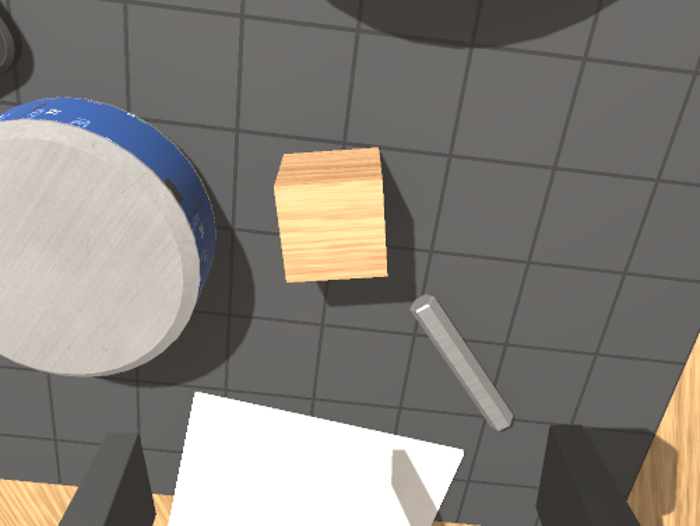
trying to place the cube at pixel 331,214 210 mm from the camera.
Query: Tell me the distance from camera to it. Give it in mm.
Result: 192
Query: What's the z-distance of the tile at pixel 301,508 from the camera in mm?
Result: 282
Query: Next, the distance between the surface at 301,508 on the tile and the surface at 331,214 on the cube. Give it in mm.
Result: 150
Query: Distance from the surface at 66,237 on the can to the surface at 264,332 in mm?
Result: 81
